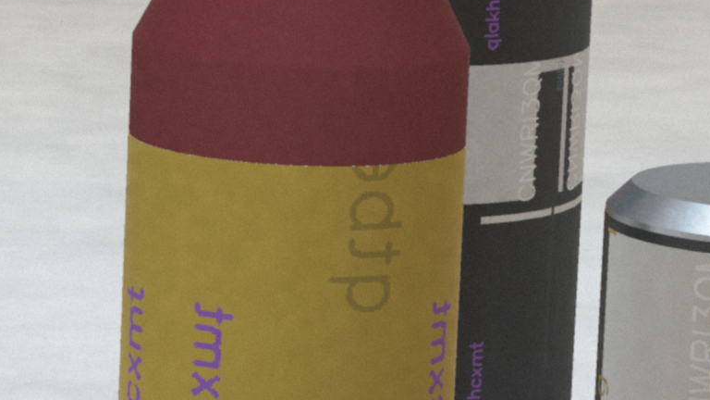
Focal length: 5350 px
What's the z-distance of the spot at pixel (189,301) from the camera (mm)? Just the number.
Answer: 1000
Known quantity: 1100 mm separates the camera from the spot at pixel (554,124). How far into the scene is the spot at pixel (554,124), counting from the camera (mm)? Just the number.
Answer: 1100
